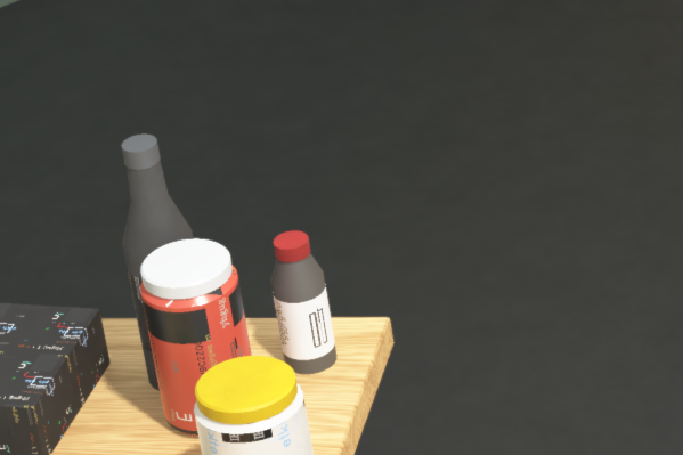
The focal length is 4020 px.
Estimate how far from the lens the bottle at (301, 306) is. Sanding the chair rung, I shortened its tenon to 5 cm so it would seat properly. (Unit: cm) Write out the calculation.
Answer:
Physical span ≈ 12.8 cm
Endpoints: (289, 231), (313, 373)
Span in pixels = √((313 - 289)² + (373 - 231)²) = 144 px
Depth = focal length · physical span / span in pixels = 4020 · 12.8 / 144 = 357.3 cm
